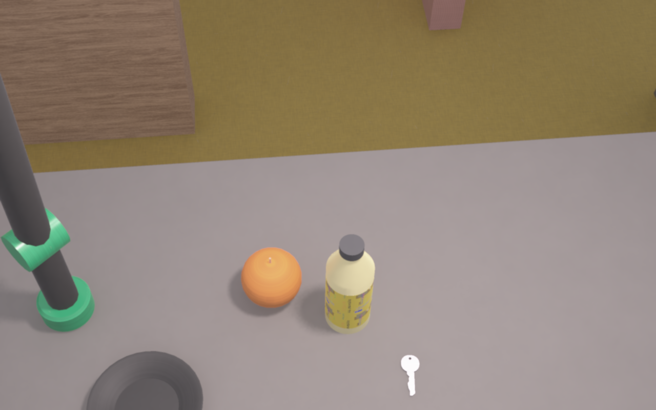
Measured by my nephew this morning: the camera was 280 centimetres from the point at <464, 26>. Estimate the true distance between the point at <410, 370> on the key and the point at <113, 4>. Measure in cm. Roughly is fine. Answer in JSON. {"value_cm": 138}
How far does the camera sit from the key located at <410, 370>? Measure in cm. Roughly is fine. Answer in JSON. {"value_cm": 110}
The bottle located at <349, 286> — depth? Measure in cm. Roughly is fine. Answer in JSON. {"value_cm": 104}
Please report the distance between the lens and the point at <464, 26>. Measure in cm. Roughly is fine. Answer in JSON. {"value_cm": 280}
